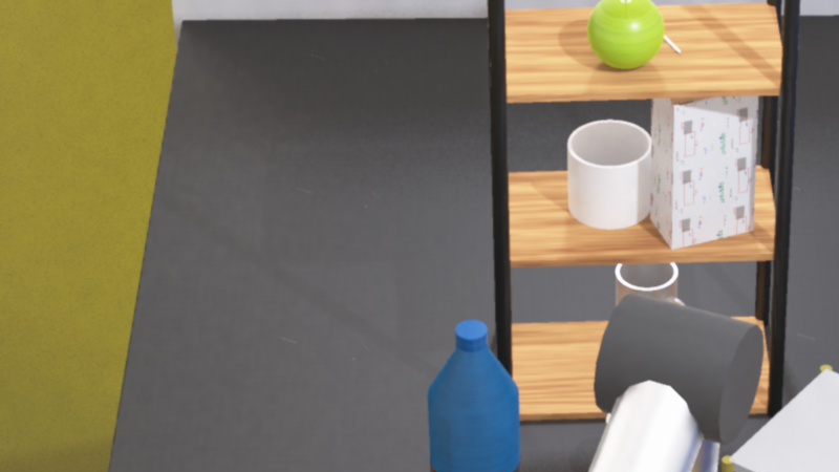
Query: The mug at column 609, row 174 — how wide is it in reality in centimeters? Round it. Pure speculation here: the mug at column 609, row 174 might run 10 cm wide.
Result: 8 cm
